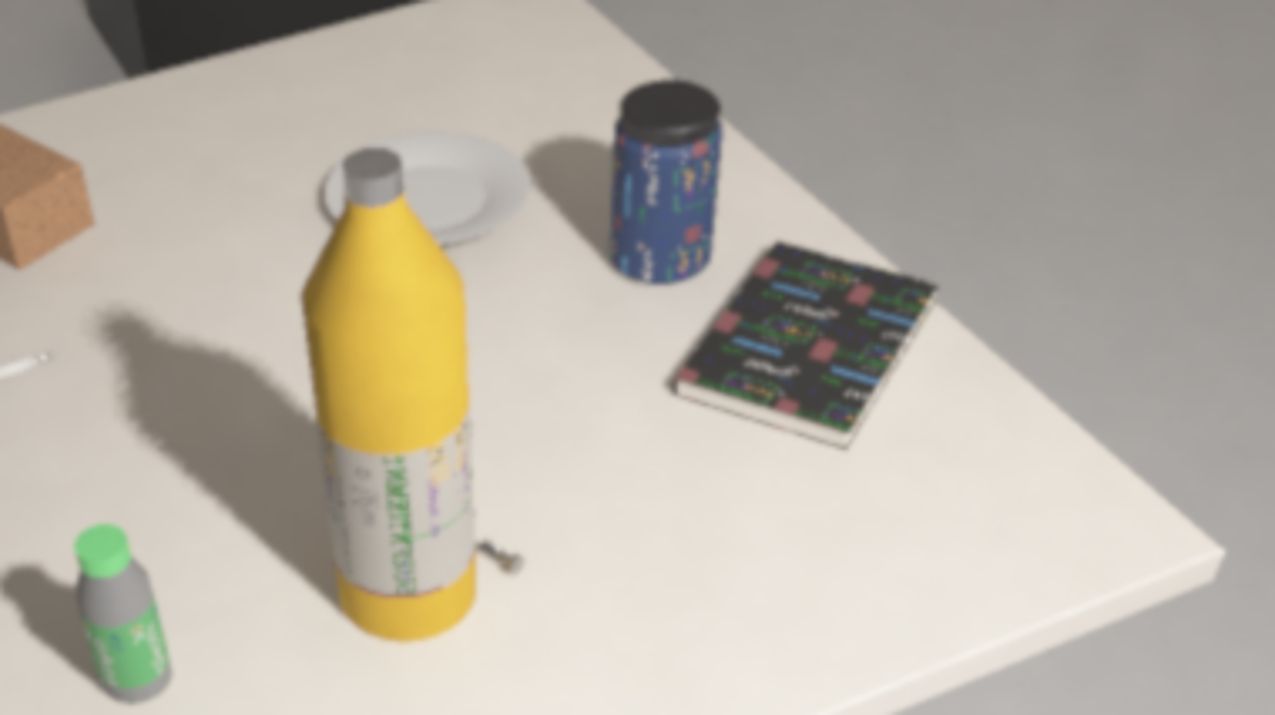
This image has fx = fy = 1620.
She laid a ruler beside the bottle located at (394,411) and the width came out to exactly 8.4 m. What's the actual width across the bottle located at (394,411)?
Roughly 8.4 cm. The 8.4 m figure must have the wrong number or unit.
